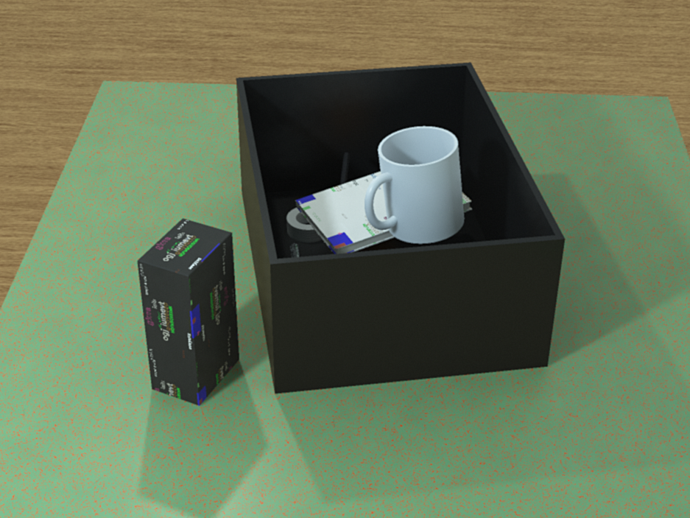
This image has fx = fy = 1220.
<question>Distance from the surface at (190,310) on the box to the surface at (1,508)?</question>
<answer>About 25.9 centimetres.</answer>
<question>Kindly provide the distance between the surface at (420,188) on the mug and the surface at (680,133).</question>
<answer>Looks like 61.4 centimetres.</answer>
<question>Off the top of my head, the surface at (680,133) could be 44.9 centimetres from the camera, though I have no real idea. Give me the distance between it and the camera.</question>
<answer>Looks like 175.1 centimetres.</answer>
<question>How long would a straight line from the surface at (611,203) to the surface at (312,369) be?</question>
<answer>Roughly 53.3 centimetres in a straight line.</answer>
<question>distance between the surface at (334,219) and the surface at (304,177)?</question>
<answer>Roughly 21.9 centimetres.</answer>
